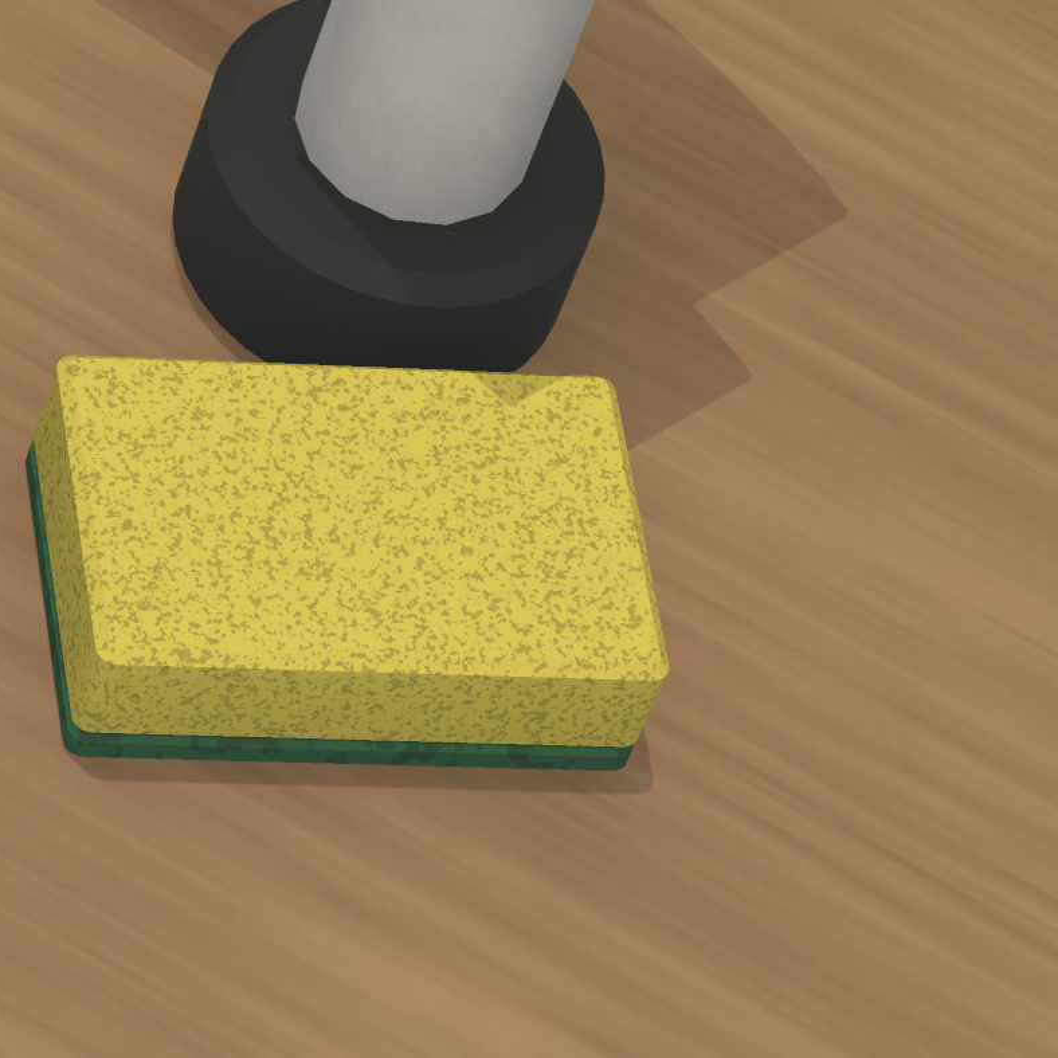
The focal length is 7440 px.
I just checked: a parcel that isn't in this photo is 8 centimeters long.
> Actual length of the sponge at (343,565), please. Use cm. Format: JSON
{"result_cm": 10}
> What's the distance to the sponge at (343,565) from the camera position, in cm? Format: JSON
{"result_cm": 122}
